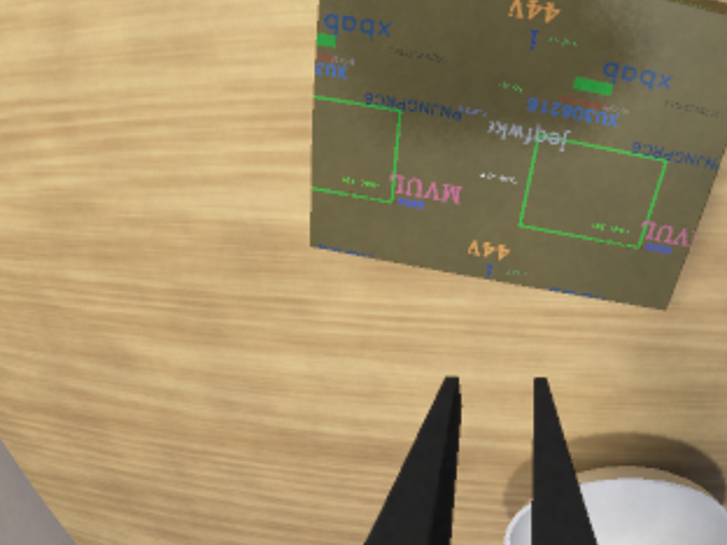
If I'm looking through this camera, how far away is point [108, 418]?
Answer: Point [108, 418] sits 471mm from the camera.
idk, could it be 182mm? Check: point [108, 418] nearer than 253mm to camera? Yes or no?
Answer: No.
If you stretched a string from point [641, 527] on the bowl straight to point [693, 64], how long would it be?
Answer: Point [641, 527] on the bowl and point [693, 64] are 314mm apart.
